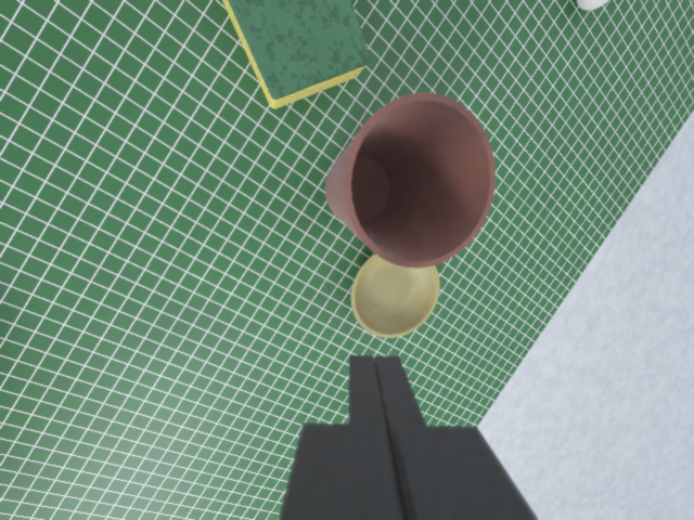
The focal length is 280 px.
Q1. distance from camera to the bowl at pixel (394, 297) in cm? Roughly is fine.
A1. 24 centimetres

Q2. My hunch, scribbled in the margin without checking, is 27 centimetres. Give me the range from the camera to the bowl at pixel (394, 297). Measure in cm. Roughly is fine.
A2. 24 centimetres

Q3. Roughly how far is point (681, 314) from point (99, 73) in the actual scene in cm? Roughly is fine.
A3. 284 centimetres

